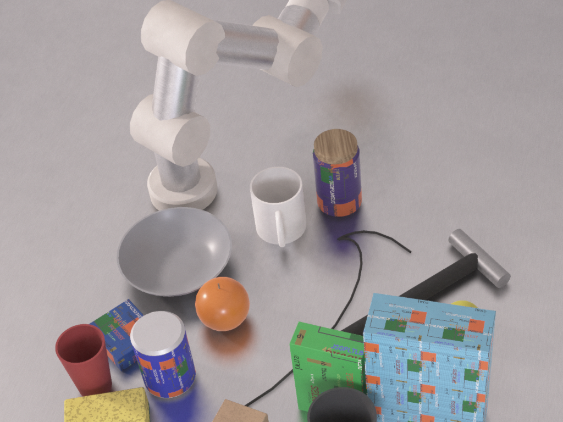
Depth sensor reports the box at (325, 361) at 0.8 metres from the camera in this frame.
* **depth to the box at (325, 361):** 0.8 metres
